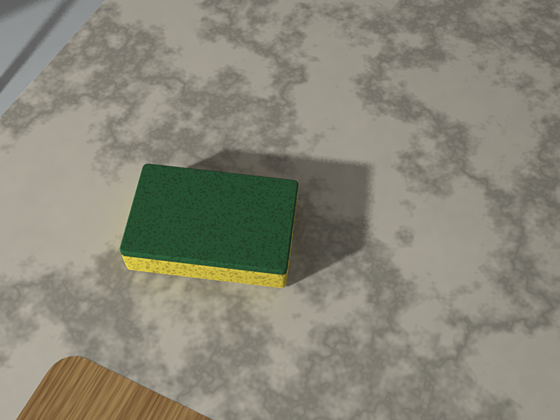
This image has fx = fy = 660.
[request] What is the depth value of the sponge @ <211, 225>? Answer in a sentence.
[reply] The sponge @ <211, 225> has a depth from the camera of 39.3 centimetres.
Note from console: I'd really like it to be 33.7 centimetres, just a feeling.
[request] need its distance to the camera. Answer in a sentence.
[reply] The sponge @ <211, 225> is at a depth of 39.3 centimetres.
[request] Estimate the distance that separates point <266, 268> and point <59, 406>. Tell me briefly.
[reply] Straight-line distance, point <266, 268> to point <59, 406>: 13.7 centimetres.
